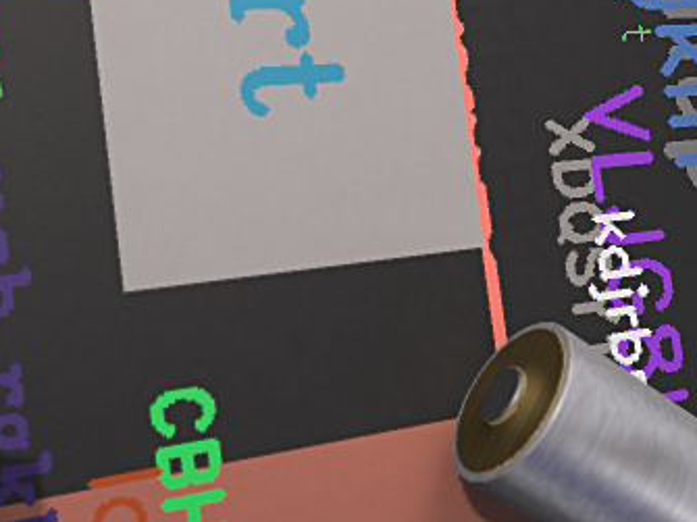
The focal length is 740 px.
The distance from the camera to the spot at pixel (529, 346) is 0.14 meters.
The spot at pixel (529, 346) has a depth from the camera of 0.14 meters.
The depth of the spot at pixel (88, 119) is 0.135 meters.
